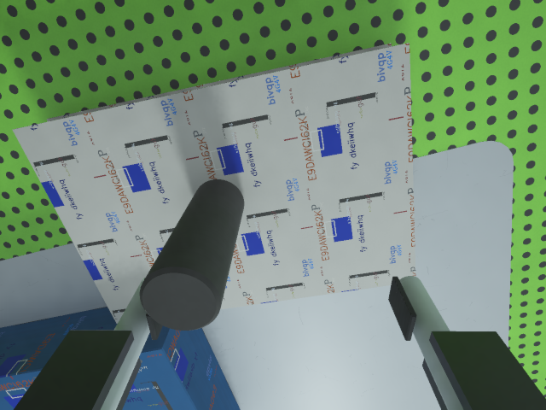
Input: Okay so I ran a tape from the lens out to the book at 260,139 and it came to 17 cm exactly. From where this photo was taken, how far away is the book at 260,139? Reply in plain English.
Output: The book at 260,139 sits 17 cm from the camera.
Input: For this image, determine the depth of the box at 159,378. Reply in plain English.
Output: Along the camera's viewing axis, the box at 159,378 is 21.4 cm out.
